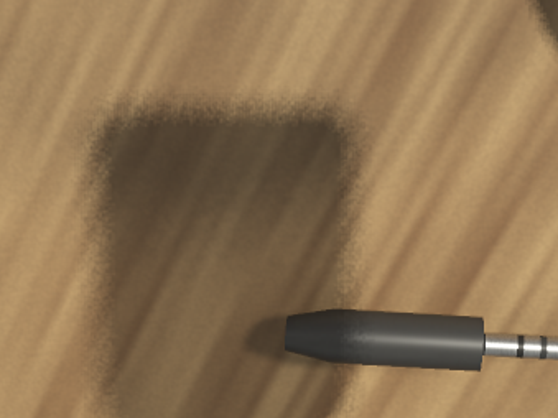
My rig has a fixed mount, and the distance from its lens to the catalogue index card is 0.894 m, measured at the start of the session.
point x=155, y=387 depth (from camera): 0.204 m
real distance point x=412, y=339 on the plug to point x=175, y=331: 0.037 m
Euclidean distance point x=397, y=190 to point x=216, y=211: 0.027 m
